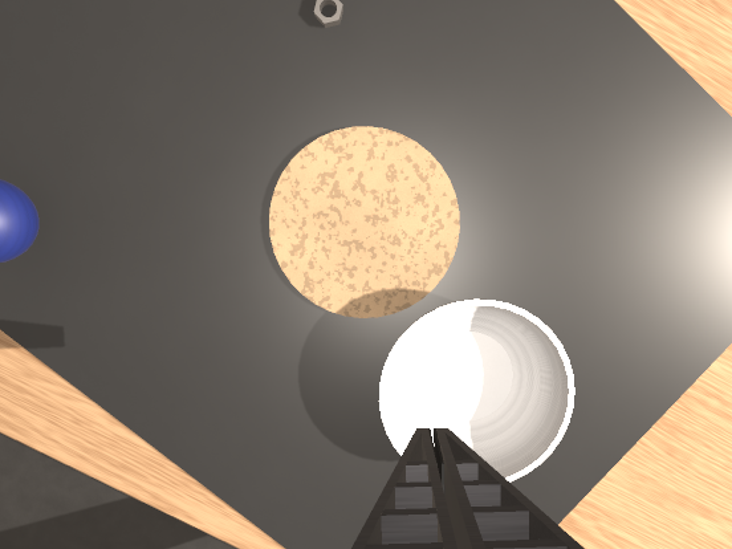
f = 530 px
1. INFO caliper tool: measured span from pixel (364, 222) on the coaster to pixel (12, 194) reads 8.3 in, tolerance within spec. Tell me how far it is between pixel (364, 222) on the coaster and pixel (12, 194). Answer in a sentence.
I get 8.3 in.
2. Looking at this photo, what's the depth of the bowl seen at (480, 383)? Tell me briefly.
Depth: 14.2 in.
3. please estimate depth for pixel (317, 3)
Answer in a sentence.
That's 13 in.
